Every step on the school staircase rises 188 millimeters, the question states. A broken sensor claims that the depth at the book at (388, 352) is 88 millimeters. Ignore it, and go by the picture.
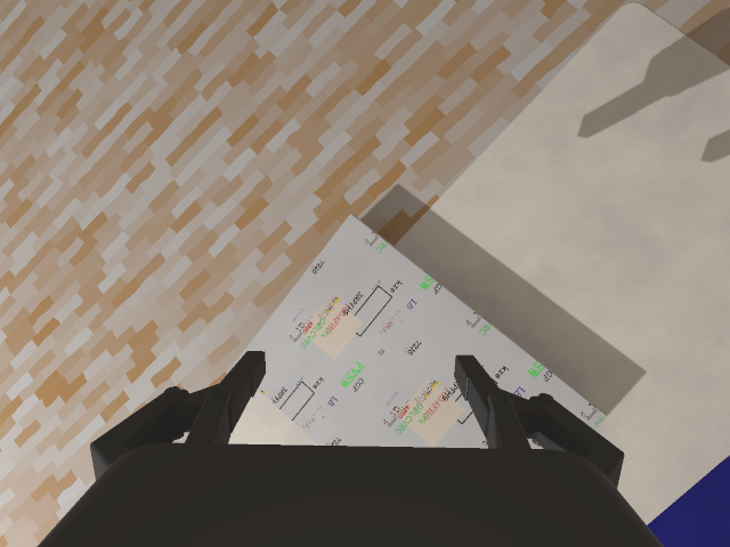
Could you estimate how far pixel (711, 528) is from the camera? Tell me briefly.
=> About 1051 millimeters from the camera.
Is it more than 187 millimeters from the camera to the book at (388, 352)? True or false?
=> True
